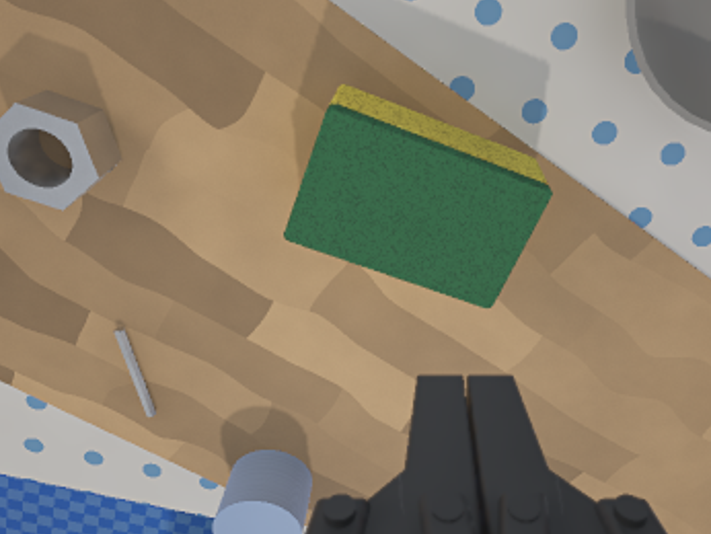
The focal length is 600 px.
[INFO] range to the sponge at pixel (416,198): 8.5 inches
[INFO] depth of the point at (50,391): 13 inches
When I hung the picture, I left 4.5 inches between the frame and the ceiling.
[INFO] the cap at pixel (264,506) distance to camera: 12.3 inches
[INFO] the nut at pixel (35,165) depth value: 10 inches
